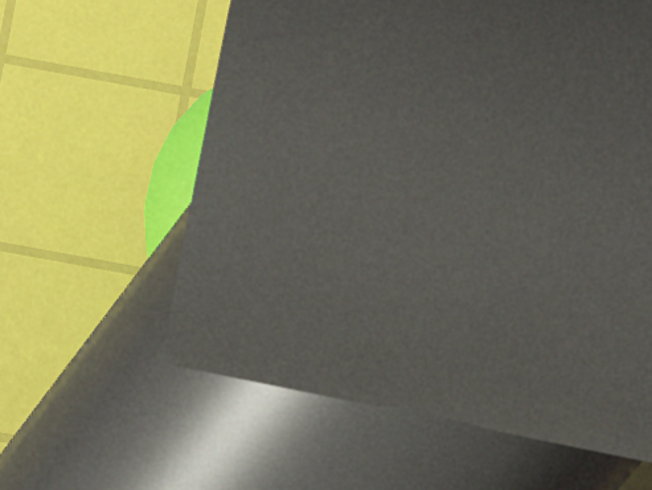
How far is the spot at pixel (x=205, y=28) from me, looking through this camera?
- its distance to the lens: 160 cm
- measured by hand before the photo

160 cm.

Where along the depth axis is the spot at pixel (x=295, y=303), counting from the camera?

The camera is 89 cm from the spot at pixel (x=295, y=303).

